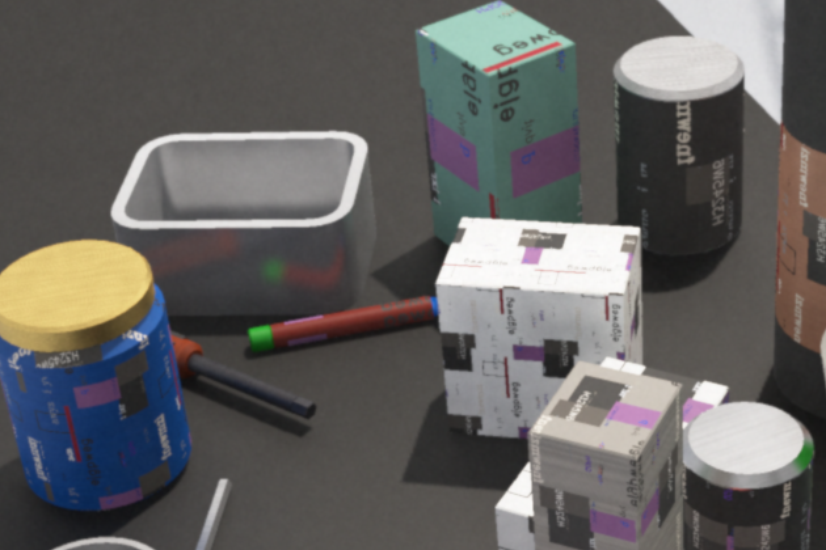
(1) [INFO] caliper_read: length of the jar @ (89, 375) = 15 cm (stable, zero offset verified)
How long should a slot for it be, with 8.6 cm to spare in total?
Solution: 23.6 cm
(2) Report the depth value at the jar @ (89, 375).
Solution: 98.2 cm
